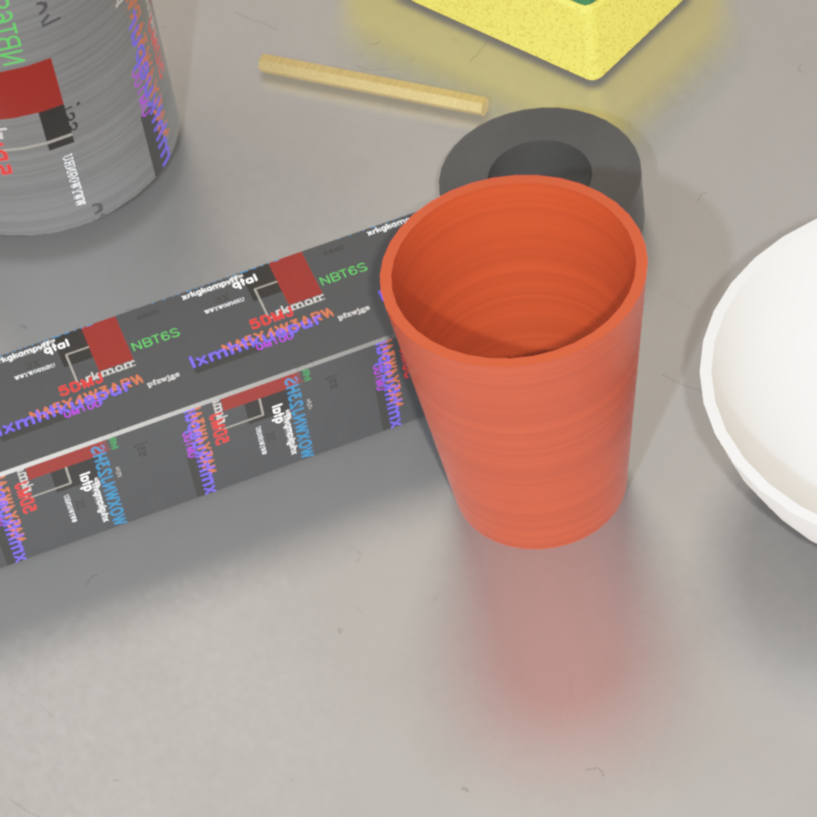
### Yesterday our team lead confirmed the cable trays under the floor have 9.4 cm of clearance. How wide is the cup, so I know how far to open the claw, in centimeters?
I'd estimate 6.4 cm.

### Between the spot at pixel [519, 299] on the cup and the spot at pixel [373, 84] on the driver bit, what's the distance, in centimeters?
Looks like 15.7 cm.

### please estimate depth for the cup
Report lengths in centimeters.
Roughly 79.1 cm from the viewpoint.

